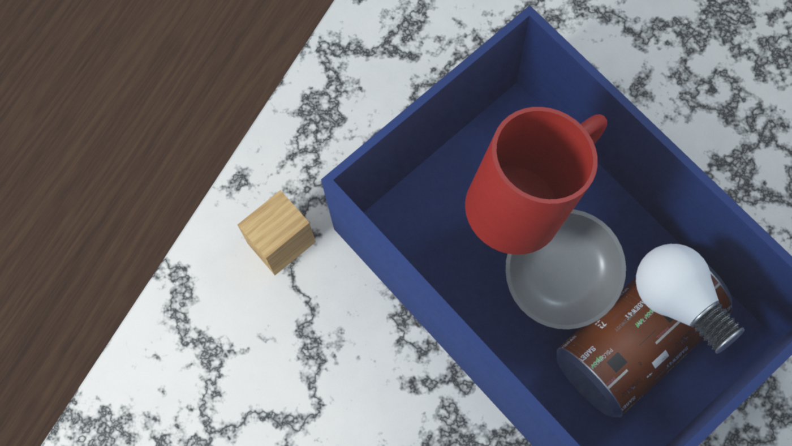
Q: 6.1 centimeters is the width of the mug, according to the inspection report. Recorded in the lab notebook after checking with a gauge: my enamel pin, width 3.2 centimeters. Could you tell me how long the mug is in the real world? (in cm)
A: 9.8 centimeters
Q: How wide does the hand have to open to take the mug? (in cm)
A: 6.1 centimeters
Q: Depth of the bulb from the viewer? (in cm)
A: 67.2 centimeters
